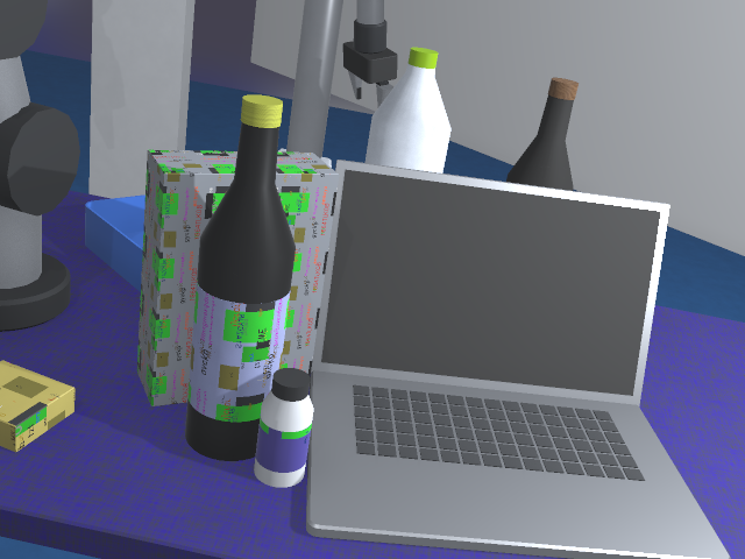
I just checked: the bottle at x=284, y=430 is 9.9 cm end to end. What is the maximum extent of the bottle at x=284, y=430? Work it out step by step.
Actual span = 9.9 cm (your figure)
Answer: 9.9 cm
